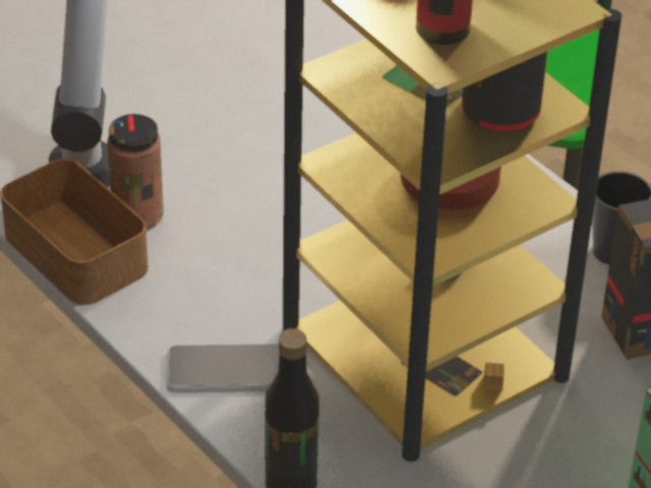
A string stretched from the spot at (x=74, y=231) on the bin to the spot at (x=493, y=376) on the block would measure 0.59 m.
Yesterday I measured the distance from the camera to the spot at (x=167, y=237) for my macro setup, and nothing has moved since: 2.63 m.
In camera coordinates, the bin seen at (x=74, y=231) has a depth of 2.63 m.
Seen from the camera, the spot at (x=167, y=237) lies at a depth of 2.63 m.
